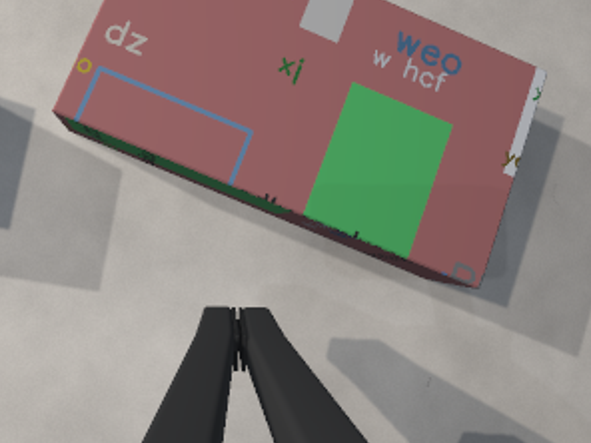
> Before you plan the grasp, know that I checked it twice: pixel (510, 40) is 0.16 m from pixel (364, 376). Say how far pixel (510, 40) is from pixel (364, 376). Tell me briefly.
Straight line: 0.16 m.
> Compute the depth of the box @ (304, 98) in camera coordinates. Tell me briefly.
The camera is 0.183 m from the box @ (304, 98).
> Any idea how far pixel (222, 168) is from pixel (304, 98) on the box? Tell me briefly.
Straight line: 0.038 m.
